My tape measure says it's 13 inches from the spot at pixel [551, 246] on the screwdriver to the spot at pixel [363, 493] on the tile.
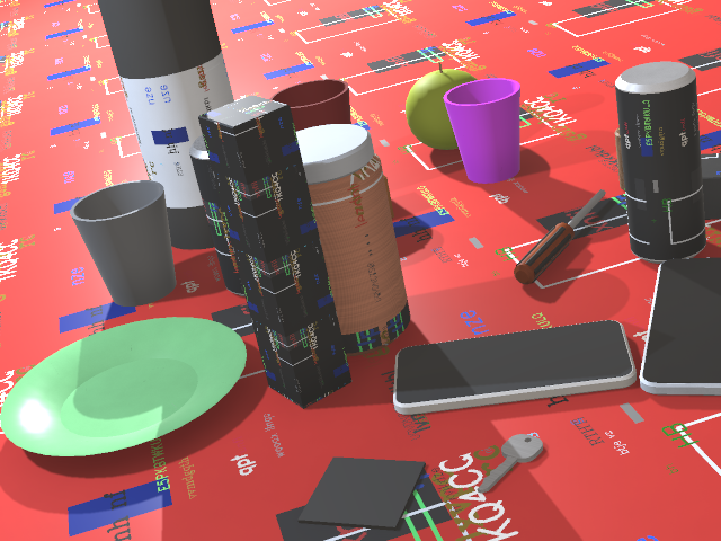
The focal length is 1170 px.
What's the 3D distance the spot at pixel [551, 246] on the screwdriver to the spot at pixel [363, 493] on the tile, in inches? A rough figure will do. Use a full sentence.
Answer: The 3D distance between the spot at pixel [551, 246] on the screwdriver and the spot at pixel [363, 493] on the tile comes to 13 inches.
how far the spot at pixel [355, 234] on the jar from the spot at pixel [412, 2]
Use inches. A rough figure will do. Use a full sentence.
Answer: The distance from the spot at pixel [355, 234] on the jar to the spot at pixel [412, 2] is 44 inches.
